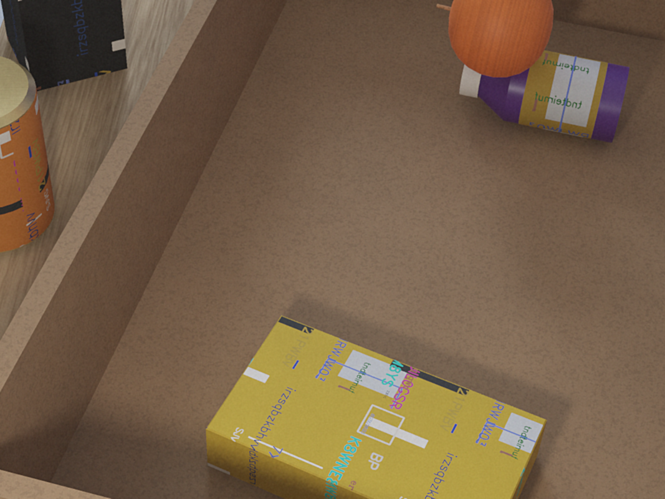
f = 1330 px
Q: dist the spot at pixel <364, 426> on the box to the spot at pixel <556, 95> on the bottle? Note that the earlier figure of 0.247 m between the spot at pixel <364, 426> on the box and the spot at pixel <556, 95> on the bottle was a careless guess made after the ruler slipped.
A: 0.309 m.
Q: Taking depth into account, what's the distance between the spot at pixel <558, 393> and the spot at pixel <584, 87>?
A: 0.233 m.
